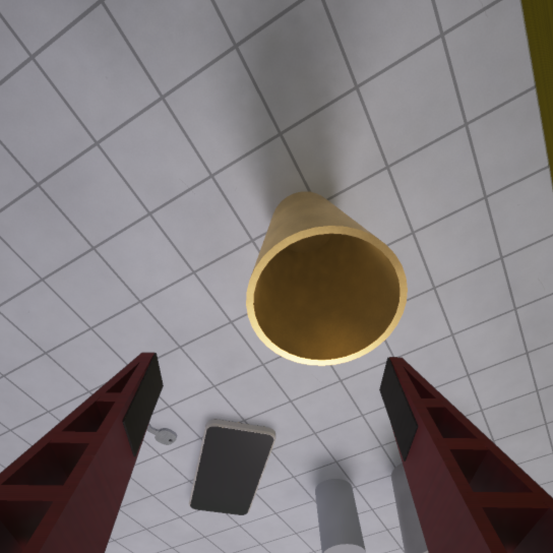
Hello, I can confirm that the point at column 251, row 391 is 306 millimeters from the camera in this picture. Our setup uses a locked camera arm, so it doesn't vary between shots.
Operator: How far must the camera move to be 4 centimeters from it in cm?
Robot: 26.6
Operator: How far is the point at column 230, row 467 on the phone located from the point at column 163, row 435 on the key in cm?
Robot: 7.9
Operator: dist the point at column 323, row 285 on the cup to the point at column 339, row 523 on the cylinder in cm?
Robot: 27.7
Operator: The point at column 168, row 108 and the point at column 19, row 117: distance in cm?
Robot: 9.2
